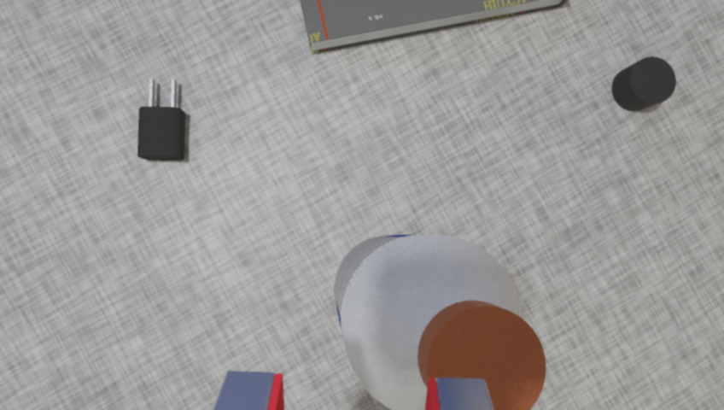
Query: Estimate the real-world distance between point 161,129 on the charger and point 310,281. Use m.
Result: Roughly 0.125 metres in a straight line.
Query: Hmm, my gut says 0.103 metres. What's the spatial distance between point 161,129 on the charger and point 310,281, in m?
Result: Just about 0.125 metres.
